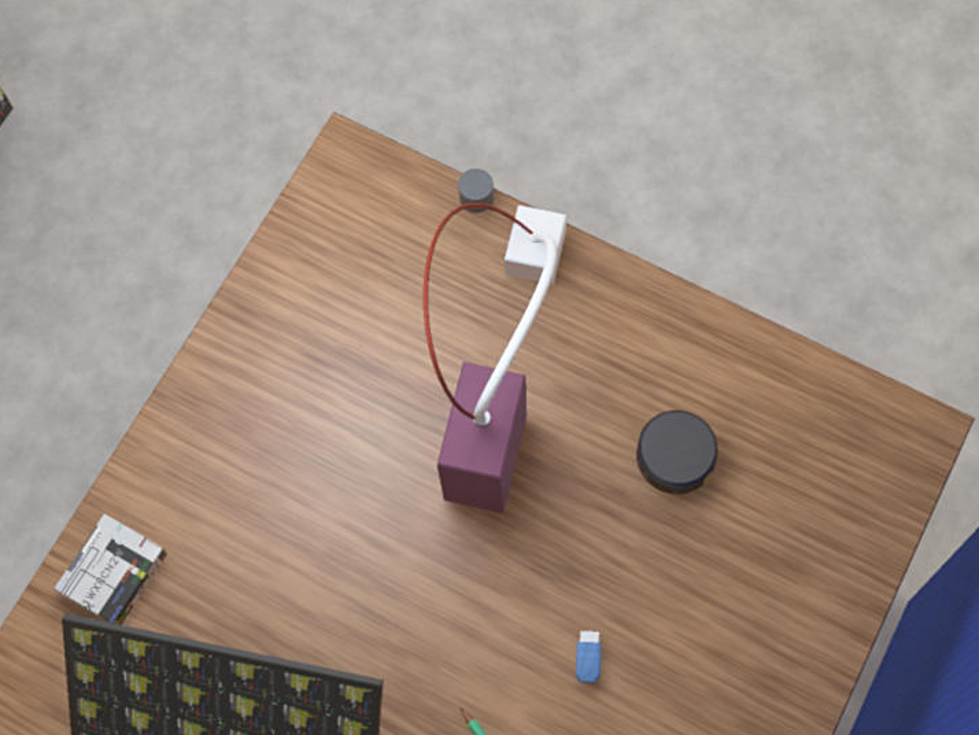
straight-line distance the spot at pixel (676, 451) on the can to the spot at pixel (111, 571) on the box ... 0.6 m
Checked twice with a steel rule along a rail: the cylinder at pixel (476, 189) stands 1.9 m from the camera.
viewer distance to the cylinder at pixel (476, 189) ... 1.9 m
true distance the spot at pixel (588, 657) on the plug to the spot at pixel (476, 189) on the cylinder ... 0.5 m
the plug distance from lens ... 1.7 m
